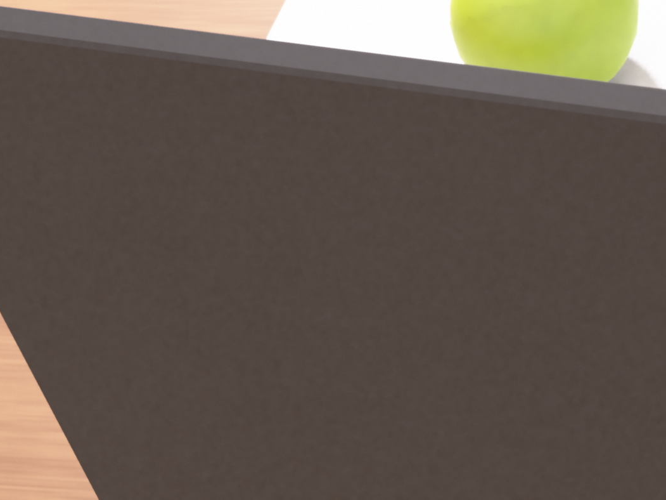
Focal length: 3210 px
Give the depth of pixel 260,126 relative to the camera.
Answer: 606 mm.
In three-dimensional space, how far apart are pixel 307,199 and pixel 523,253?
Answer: 45 mm.
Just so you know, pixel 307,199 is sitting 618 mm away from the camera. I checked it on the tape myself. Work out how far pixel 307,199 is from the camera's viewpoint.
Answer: 618 mm.
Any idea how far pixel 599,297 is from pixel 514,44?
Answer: 594 mm.
